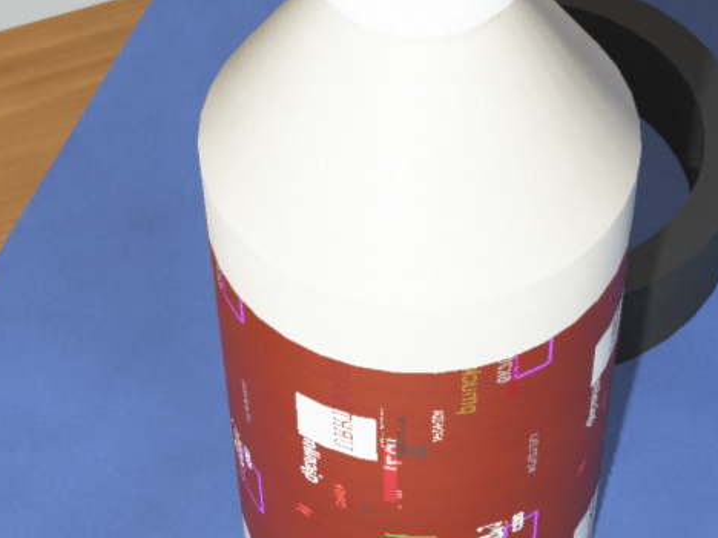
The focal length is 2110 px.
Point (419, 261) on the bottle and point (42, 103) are 219 millimetres apart.
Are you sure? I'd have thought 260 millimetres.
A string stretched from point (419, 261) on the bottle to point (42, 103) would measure 219 millimetres.
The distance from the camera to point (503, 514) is 347 millimetres.
